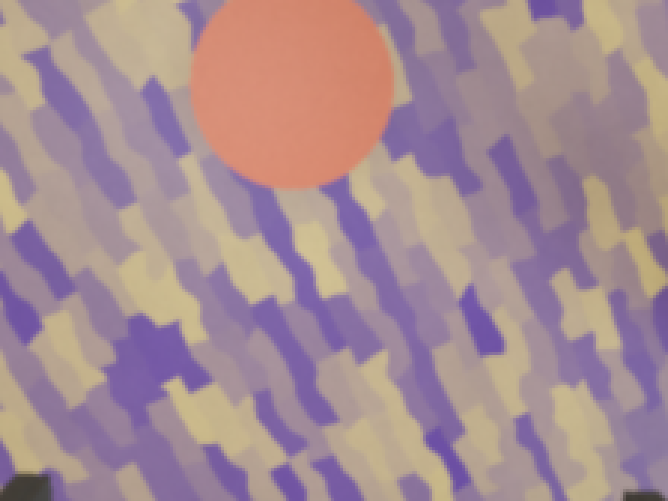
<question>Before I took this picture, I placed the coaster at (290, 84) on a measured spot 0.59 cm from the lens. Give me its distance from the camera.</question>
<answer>That 0.59 cm doesn't fit this picture. I'd estimate 36 cm.</answer>
